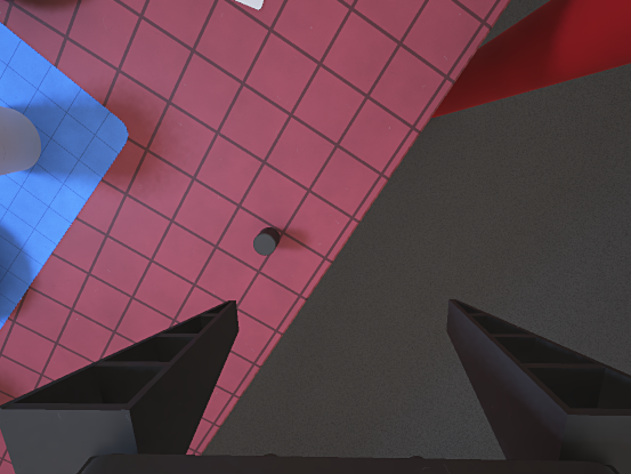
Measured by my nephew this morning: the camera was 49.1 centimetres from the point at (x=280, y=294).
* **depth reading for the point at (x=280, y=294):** 49.1 centimetres
